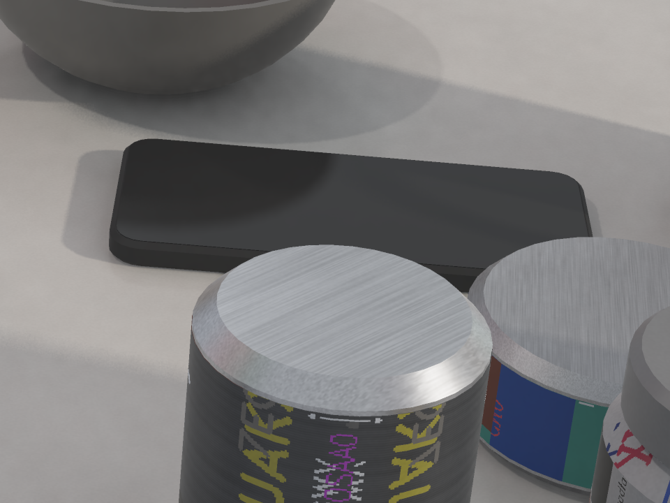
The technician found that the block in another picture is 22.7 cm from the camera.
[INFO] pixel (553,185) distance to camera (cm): 73
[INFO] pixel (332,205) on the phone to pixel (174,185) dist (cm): 4.9
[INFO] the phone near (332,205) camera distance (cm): 70.5
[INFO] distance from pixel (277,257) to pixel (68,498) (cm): 17.7
